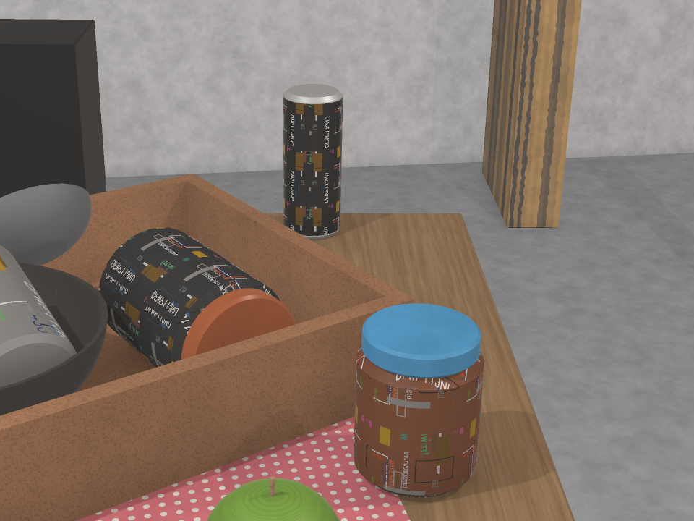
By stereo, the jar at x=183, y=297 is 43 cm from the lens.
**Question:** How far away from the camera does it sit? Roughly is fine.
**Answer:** 43 cm

